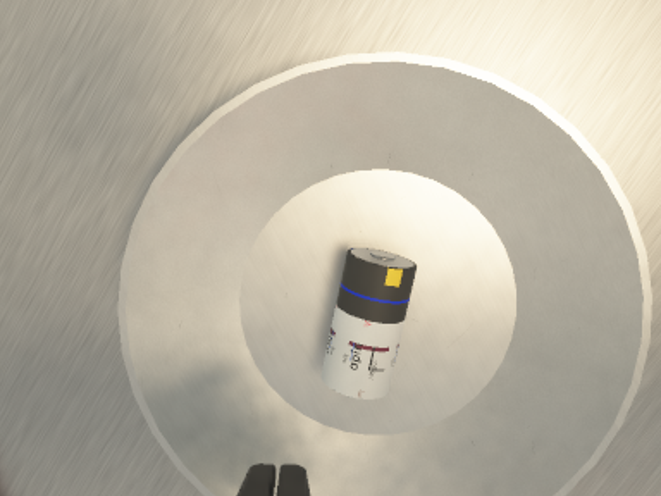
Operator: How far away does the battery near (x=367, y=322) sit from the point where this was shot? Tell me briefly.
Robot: Roughly 21.9 centimeters.
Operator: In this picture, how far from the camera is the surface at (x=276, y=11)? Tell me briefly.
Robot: About 22.4 centimeters.
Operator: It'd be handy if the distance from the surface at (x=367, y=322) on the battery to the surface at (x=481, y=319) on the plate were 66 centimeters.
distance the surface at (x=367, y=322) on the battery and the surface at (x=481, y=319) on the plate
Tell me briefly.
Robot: About 5.3 centimeters.
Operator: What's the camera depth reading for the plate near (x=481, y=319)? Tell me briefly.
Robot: 24.4 centimeters, roughly.
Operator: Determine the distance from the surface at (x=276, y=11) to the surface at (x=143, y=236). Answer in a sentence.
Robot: I'd say 9.6 centimeters.
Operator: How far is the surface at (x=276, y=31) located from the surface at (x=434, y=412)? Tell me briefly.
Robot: 16.2 centimeters
